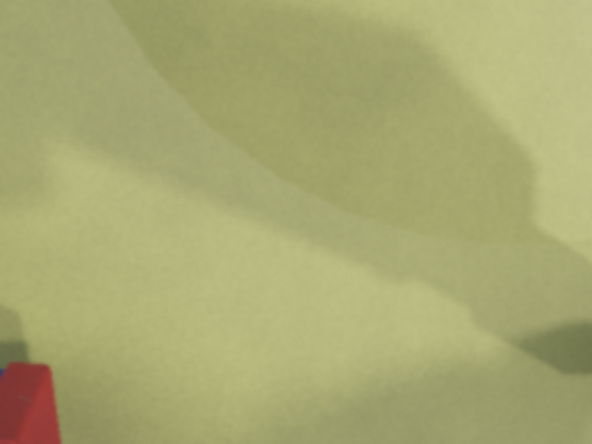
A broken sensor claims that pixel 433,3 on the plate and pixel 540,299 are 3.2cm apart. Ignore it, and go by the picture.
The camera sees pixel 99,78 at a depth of 11.9cm.
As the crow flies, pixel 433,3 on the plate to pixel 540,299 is 4.7cm.
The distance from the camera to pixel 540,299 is 13cm.
